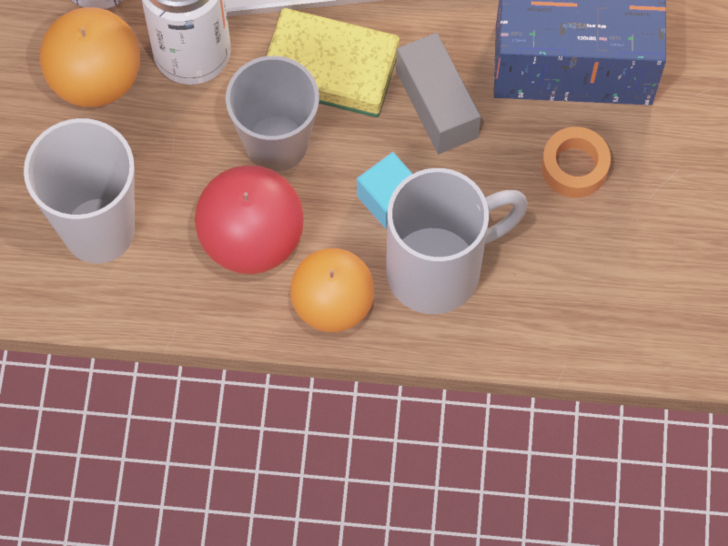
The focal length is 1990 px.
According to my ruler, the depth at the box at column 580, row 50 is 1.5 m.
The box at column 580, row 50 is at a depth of 1.5 m.
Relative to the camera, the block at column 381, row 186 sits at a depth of 1.5 m.
